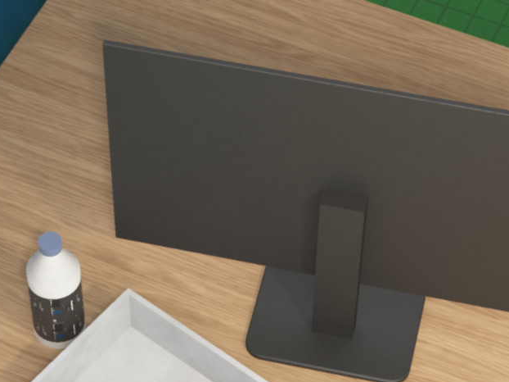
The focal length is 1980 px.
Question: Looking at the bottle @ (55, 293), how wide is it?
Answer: 0.07 meters

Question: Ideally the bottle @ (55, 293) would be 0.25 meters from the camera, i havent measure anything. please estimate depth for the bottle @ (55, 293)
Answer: 2.52 meters

